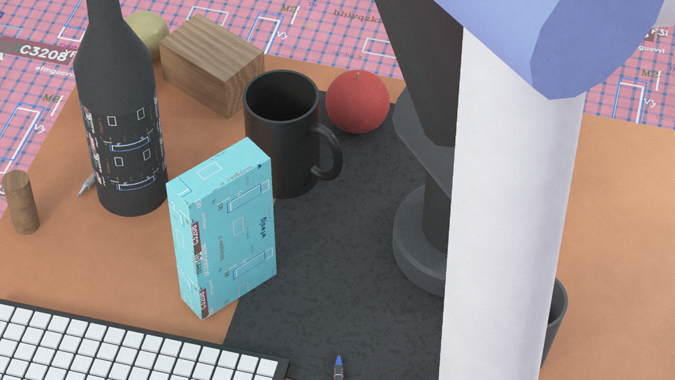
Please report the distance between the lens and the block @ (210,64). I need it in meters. 1.541 m
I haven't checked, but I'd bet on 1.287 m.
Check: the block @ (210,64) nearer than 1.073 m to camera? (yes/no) no
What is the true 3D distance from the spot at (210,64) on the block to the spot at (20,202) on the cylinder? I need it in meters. 0.264 m
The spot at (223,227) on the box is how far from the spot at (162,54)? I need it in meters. 0.338 m
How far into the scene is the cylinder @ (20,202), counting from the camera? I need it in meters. 1.418 m
